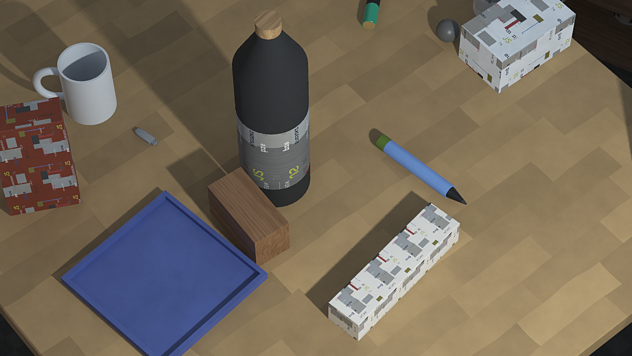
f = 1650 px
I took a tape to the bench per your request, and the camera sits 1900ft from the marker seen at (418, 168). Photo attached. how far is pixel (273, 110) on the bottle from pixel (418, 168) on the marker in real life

0.8ft

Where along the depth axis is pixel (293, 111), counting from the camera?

6.3ft

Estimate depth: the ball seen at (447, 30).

7.2ft

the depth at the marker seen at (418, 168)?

Roughly 6.8ft. The 1900ft figure must have the wrong number or unit.

